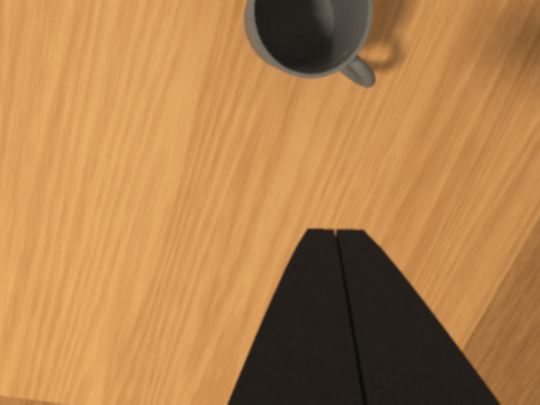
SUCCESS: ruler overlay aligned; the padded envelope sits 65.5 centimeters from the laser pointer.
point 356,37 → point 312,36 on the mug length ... 8.4 centimeters
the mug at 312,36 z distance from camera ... 36.9 centimeters
